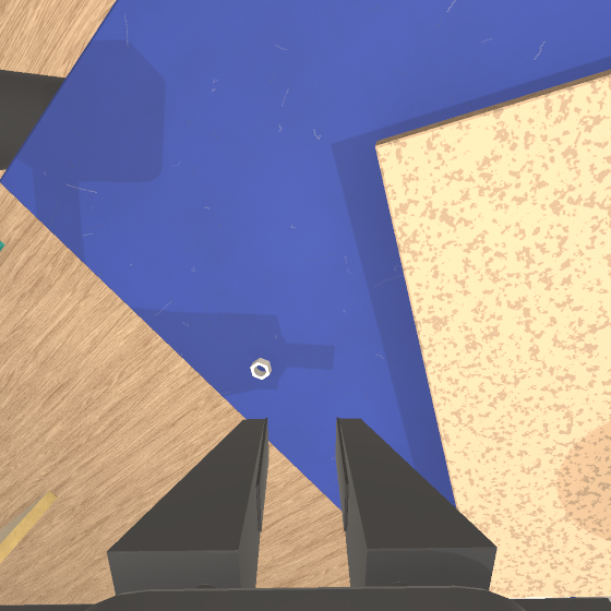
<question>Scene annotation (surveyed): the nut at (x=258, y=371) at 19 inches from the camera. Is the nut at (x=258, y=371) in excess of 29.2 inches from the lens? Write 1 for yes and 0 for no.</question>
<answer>0</answer>
